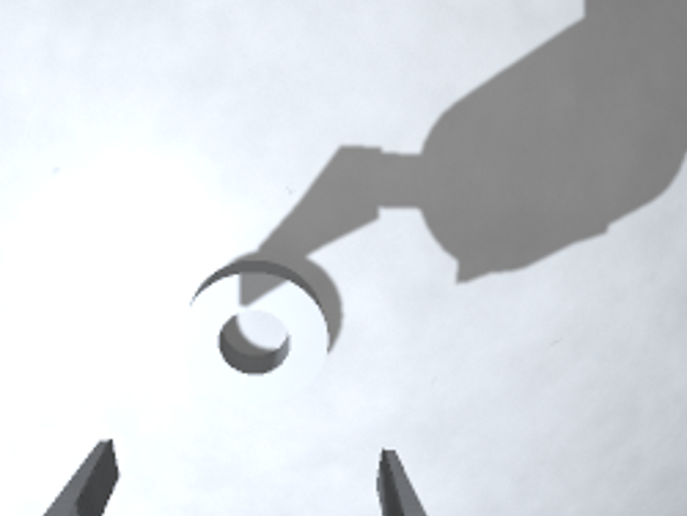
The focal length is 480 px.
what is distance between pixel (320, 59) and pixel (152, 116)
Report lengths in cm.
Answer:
About 7.6 cm.
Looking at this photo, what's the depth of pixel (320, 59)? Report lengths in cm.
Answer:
About 19.6 cm.
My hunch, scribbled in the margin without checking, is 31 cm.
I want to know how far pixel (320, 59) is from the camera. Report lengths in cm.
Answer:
About 19.6 cm.
